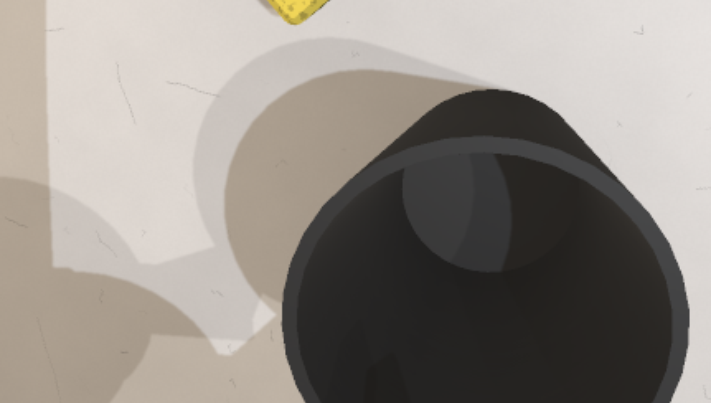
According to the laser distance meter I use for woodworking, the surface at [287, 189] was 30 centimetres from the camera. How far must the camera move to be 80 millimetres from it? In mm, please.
220 millimetres.
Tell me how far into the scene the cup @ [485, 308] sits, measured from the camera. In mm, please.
277 millimetres.
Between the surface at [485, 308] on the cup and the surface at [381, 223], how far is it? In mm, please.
37 millimetres.
